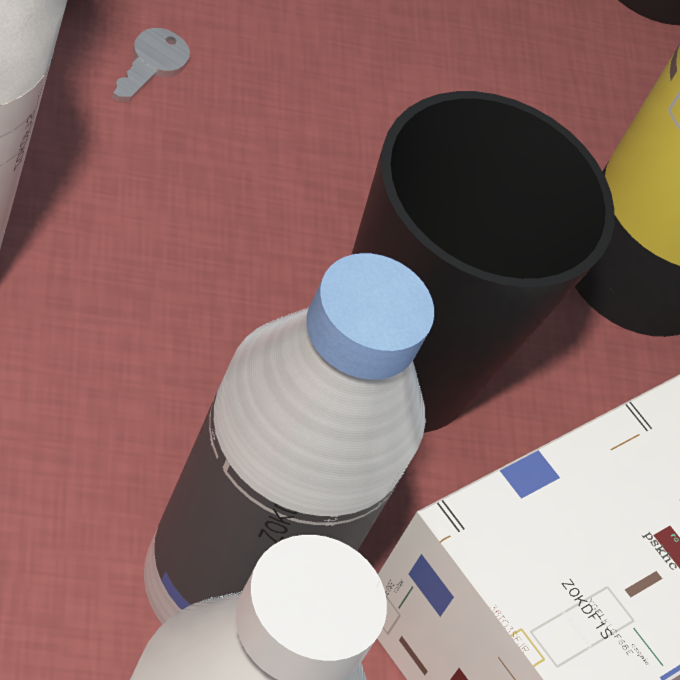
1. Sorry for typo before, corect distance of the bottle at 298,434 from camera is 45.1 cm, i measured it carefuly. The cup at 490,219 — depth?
56.8 cm
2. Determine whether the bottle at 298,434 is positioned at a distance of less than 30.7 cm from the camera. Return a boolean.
False
